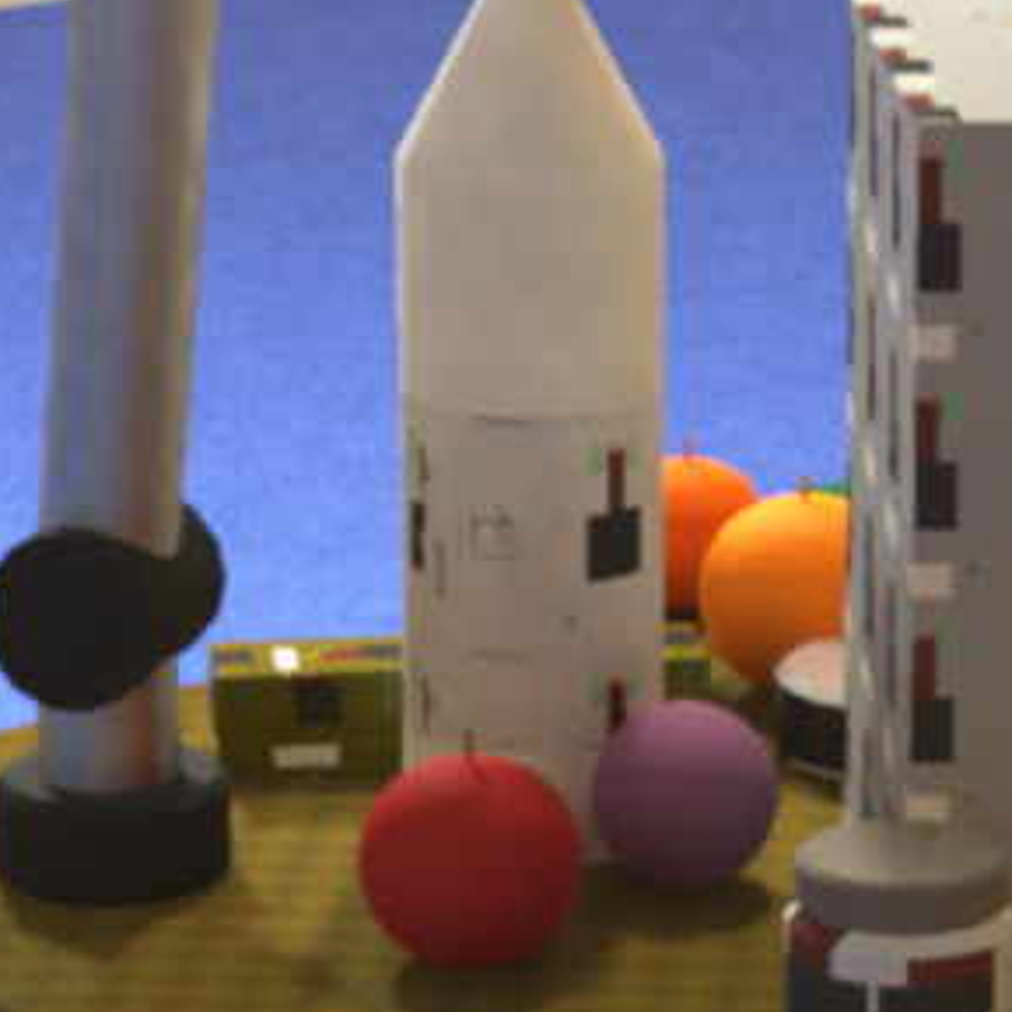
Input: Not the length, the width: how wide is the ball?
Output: 0.06 metres.
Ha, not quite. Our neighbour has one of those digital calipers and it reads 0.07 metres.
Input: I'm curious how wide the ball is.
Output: 0.07 metres.
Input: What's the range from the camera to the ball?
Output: 2.16 metres.
